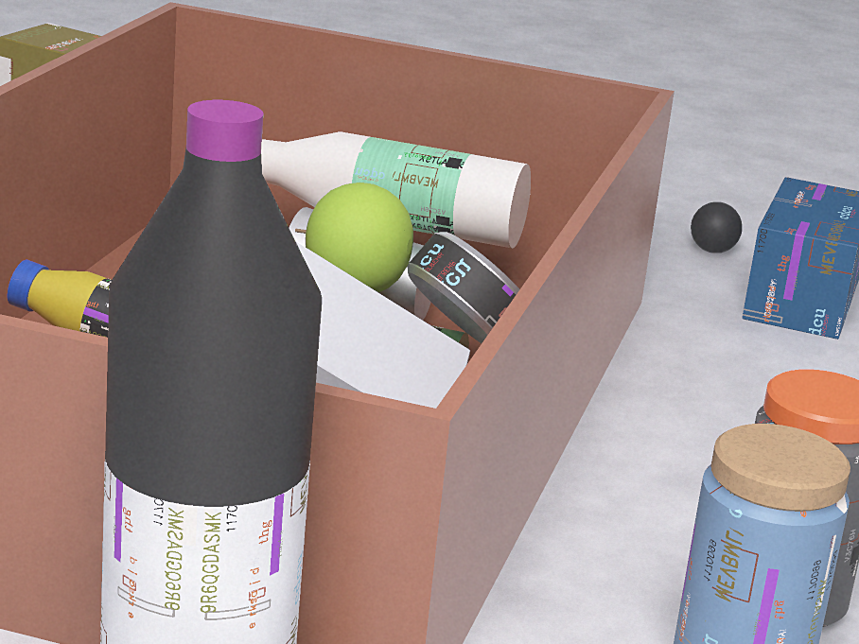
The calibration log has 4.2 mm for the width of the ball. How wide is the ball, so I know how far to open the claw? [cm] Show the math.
4.2 mm can't be right, so I'll go by the picture.
Distance from the camera: about 152.3 cm
Edge pixels: (698, 245), (734, 209)
Size in pixels = sqrt((734 - 698)^2 + (245 - 209)^2) = 51 px
Focal length: about 1840 px
True size = distance from the camera * size in pixels / focal length = 152.3 * 51 / 1840 = 4.2 cm
